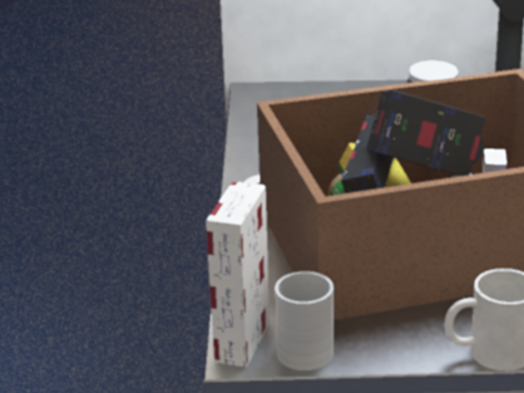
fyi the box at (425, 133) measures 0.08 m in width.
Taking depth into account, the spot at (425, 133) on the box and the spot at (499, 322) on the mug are 0.27 m apart.
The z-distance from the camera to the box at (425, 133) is 1.55 m.
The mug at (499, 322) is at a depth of 1.4 m.
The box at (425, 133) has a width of 0.08 m.
